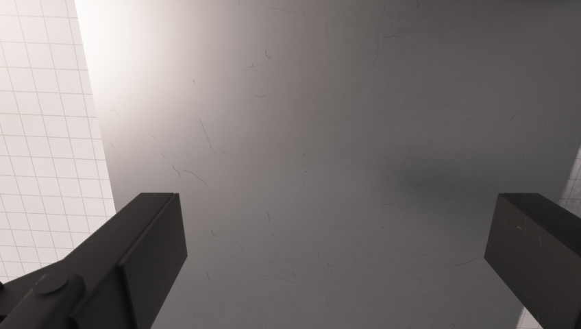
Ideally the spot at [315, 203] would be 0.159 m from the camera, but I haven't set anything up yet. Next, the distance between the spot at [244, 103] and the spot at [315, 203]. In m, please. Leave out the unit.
0.06

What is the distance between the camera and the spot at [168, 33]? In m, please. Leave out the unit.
0.14

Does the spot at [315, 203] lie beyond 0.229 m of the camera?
No.

